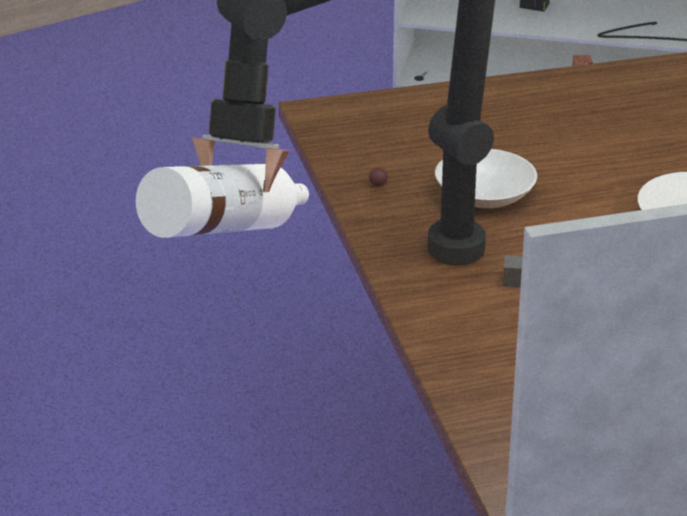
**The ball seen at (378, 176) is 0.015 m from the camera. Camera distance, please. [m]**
I think there's been a mix-up: it looks like 2.71 m, not 0.015 m.

